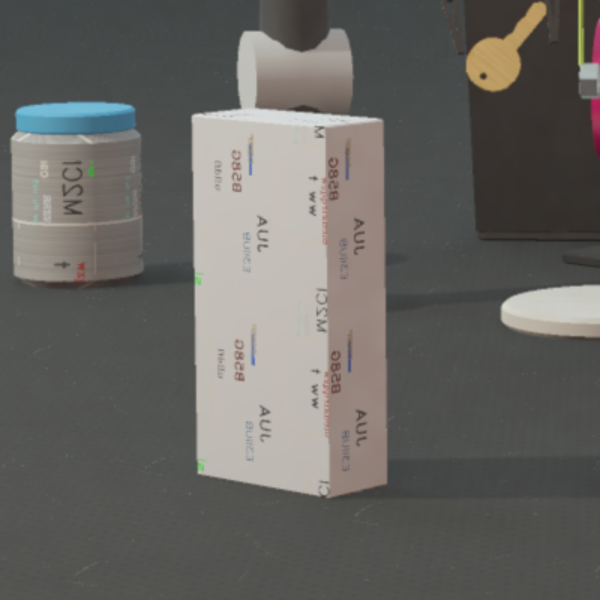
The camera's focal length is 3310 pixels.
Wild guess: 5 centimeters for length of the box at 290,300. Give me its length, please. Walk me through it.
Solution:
Depth ≈ 160.7 cm
Edge pixels: (287, 111), (292, 490)
Span in pixels = √((292 − 287)² + (490 − 111)²) = 379 px
Actual span = depth × span in pixels / focal length = 160.7 × 379 / 3310 = 18.4 cm
